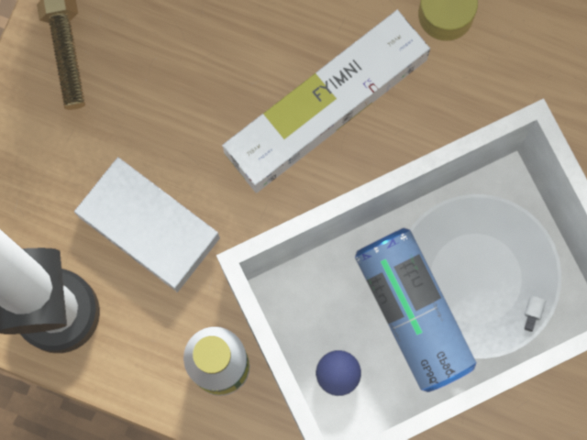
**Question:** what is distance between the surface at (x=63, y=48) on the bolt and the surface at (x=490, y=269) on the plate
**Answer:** 43.1 centimeters.

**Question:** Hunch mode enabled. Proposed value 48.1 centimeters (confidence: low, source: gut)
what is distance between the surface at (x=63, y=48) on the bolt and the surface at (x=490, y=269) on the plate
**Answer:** 43.1 centimeters.

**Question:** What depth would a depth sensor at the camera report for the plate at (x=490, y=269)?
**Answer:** 131.9 centimeters.

